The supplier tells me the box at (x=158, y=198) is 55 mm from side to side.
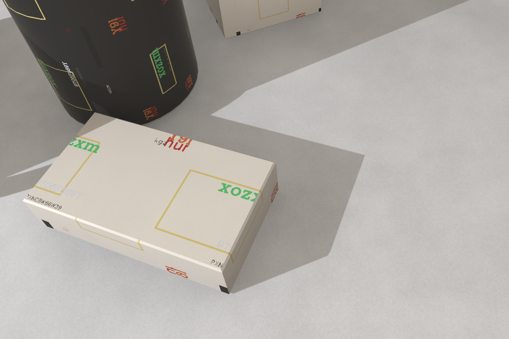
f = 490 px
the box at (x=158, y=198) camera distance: 193 mm
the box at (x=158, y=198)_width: 55 mm
